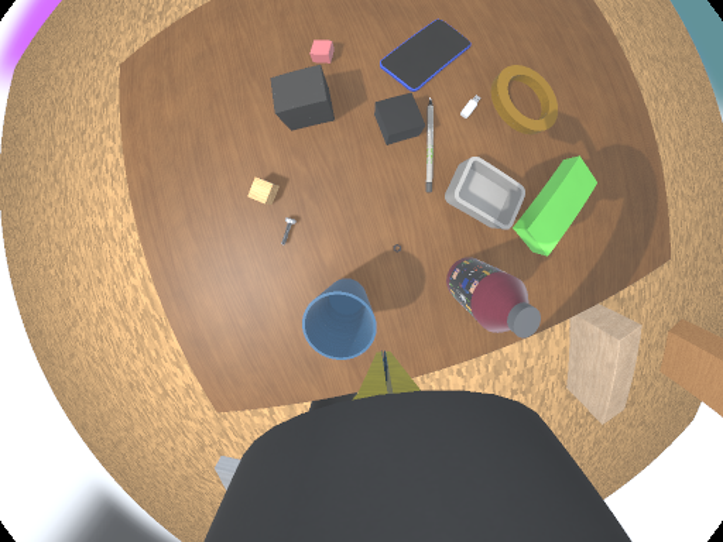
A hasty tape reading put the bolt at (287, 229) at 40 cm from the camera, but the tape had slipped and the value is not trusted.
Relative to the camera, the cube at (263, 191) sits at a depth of 32.9 cm.
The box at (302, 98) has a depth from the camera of 26.1 cm.
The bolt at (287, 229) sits 35.7 cm from the camera.
